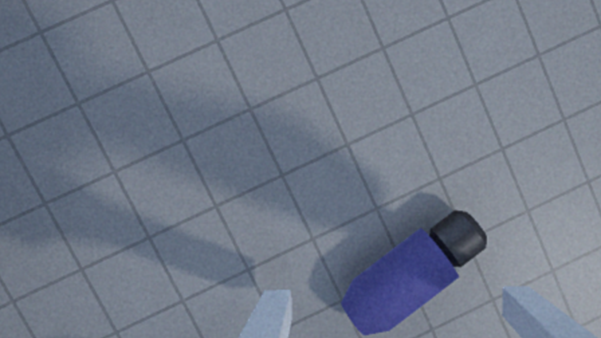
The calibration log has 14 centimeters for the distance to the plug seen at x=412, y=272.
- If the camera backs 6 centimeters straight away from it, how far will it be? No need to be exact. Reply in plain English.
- Going by the figure you gave, it's 20 centimeters.
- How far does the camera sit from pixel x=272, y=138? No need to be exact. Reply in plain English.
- In camera coordinates, pixel x=272, y=138 has a depth of 15 centimeters.
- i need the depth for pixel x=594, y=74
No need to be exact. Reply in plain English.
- Pixel x=594, y=74 is at a depth of 15 centimeters.
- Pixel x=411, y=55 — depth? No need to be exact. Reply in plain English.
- The distance from the camera to pixel x=411, y=55 is 15 centimeters.
